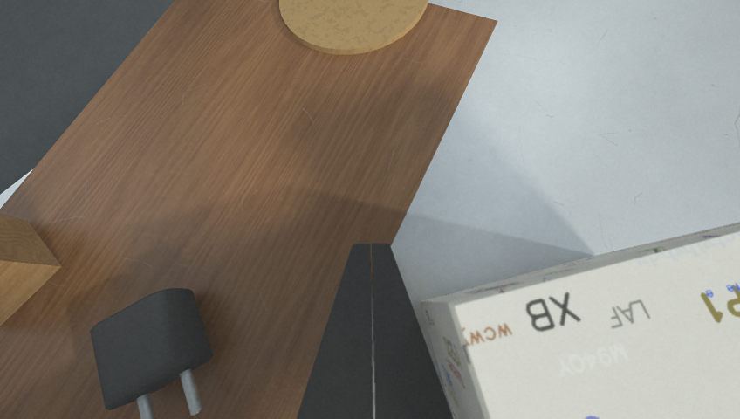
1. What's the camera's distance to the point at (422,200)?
14.4 cm
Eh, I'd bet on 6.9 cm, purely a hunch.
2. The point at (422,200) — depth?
14.4 cm
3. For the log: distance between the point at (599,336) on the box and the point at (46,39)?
220.6 cm
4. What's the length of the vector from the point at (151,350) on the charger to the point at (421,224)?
12.2 cm
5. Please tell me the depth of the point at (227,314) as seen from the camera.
13.7 cm
